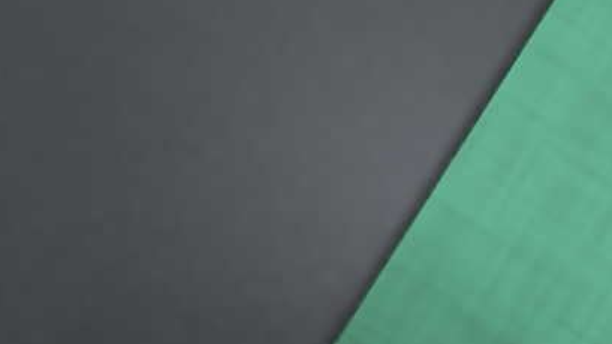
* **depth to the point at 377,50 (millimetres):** 117
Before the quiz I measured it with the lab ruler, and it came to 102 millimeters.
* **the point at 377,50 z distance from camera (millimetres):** 102
